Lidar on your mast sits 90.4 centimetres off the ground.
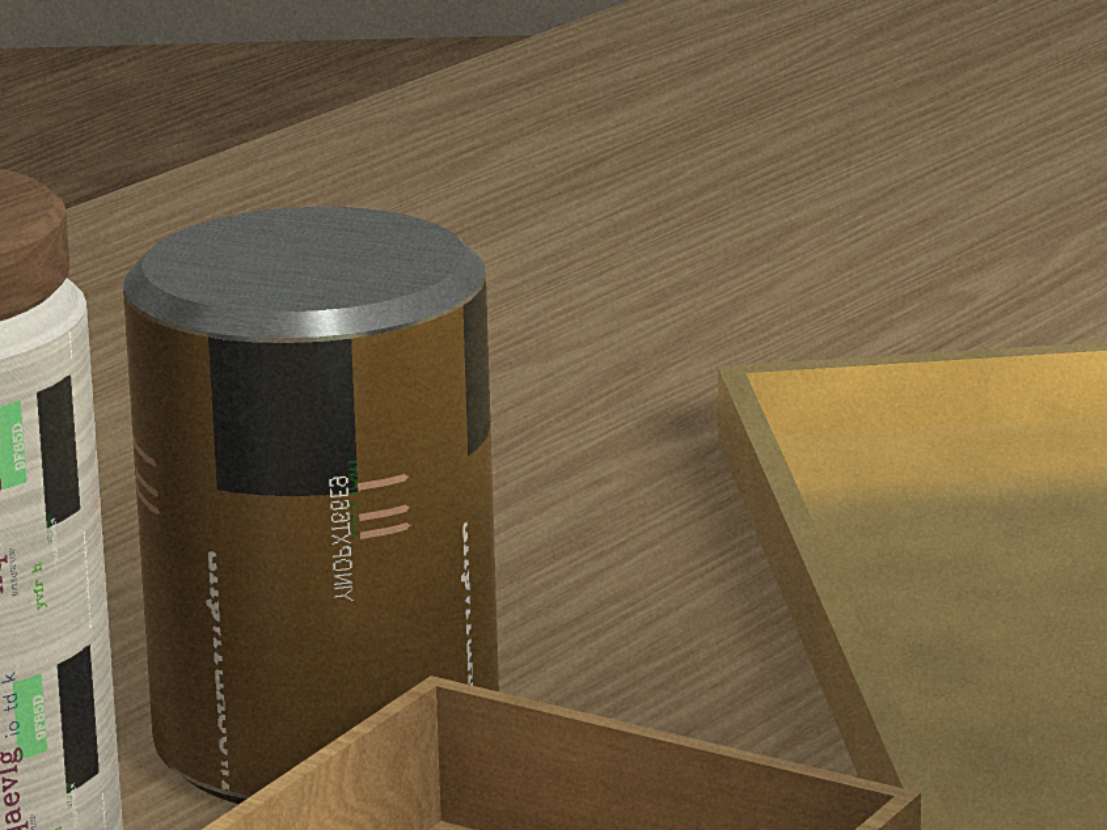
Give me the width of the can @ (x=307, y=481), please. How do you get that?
Distance from the camera: about 86.5 cm
Endpoints: (137, 513), (492, 490)
Size in pixels = sqrt((492 - 137)^2 + (513 - 490)^2) = 356 px
Focal length: about 4210 px
Actual size = distance from the camera * size in pixels / focal length = 86.5 * 356 / 4210 = 7.3 cm
